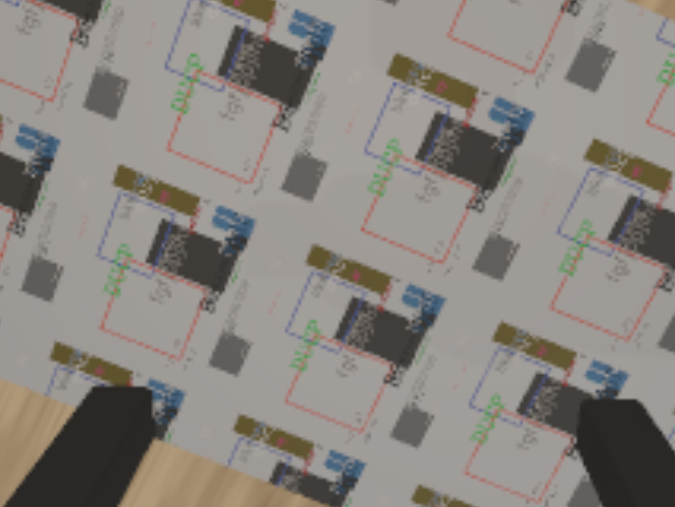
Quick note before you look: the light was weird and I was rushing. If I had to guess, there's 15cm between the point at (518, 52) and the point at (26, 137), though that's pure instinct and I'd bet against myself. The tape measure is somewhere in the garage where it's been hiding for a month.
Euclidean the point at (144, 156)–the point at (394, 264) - 9.4cm
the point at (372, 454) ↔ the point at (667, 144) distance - 15.3cm
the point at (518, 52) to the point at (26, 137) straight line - 16.7cm
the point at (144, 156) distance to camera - 20.7cm
